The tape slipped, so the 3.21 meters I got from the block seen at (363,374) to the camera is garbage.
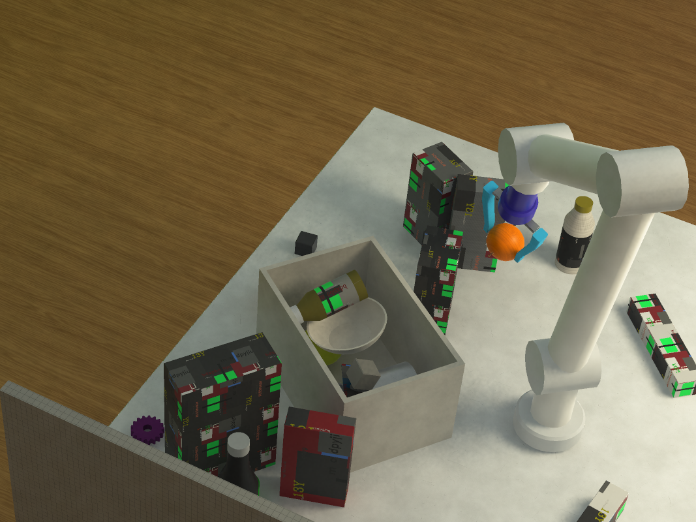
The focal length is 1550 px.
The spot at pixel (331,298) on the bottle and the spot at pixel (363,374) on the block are 0.15 meters apart.
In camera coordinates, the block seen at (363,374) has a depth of 2.3 meters.
